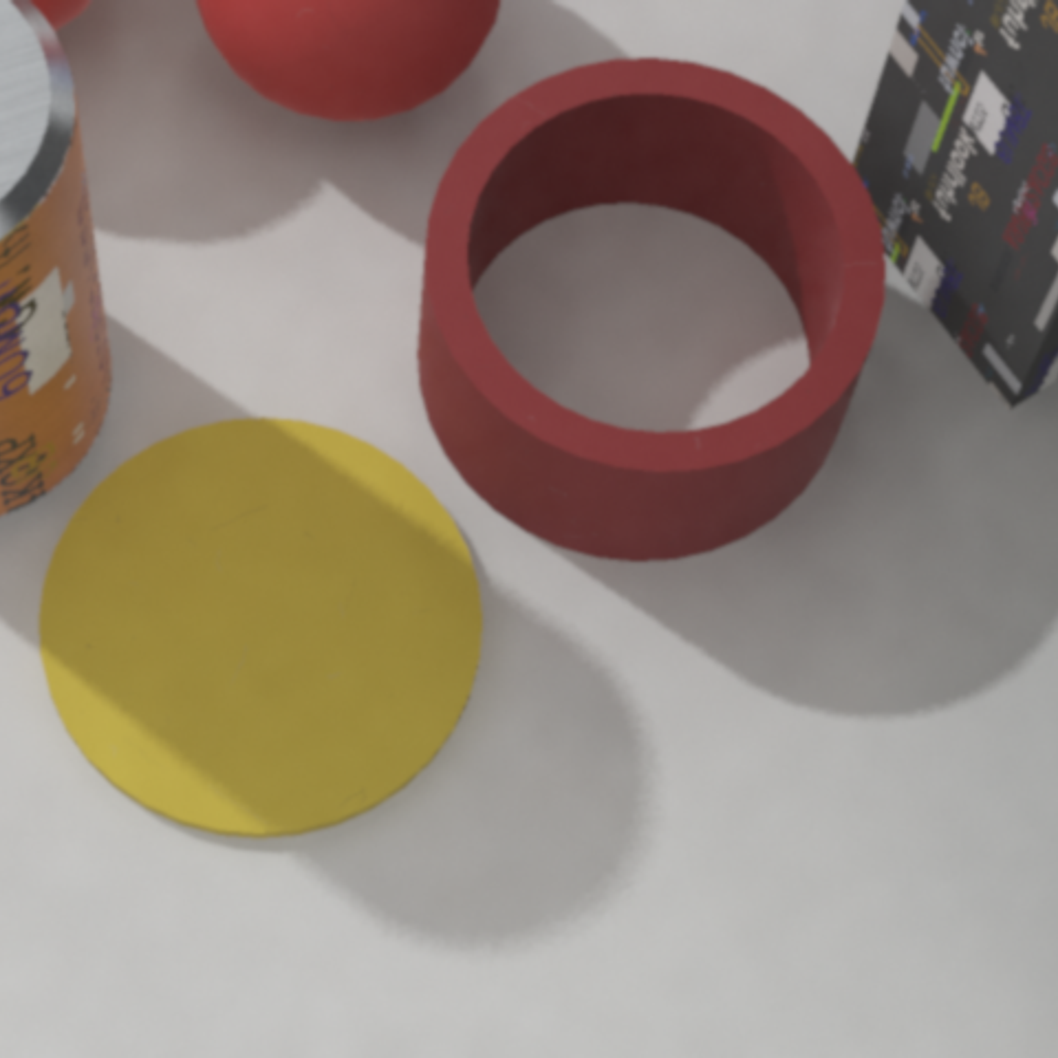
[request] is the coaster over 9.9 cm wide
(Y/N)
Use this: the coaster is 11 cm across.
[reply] Y
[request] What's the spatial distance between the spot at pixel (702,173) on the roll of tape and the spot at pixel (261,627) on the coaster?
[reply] about 16.6 cm
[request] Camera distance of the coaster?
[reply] about 79.1 cm
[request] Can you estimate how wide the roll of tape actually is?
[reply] about 11 cm
